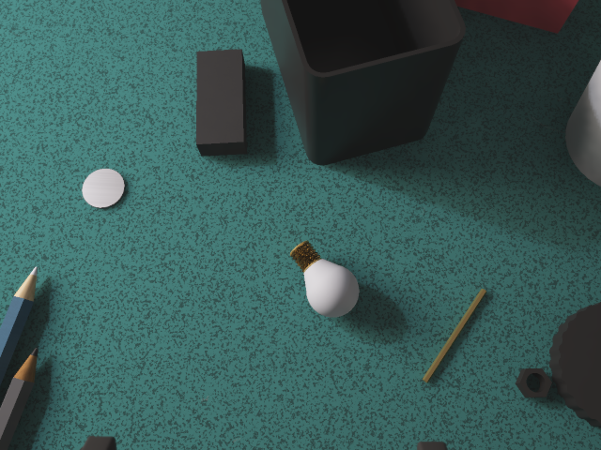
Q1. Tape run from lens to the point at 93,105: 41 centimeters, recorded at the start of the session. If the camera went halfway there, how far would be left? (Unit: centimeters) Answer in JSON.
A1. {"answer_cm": 20.5}

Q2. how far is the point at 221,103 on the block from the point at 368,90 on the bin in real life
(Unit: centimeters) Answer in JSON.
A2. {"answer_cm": 11.7}

